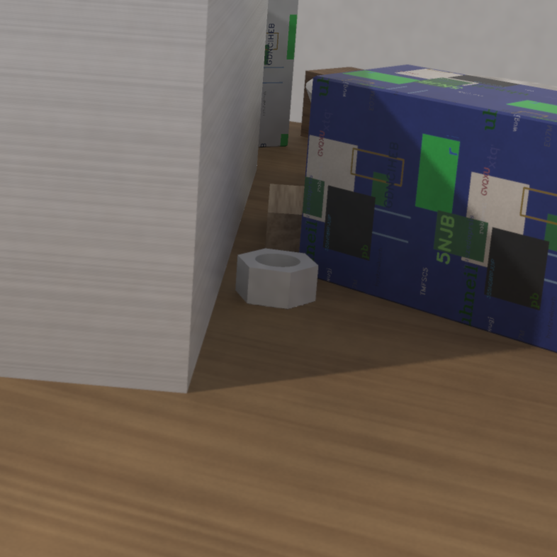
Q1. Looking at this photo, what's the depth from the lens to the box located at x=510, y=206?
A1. 443 millimetres

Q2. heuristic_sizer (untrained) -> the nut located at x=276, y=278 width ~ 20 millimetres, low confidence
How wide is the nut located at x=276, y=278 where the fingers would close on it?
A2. 28 millimetres

